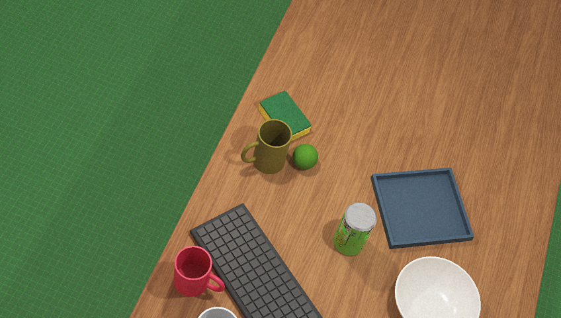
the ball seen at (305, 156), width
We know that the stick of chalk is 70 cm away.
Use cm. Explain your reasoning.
Distance from the camera ≈ 166.9 cm
Opposite edges: (292, 156), (317, 156)
Size in pixels = 317 − 292 = 25 px
Focal length ≈ 770 px
Real size = distance from the camera × size in pixels / focal length = 166.9 × 25 / 770 = 5.4 cm
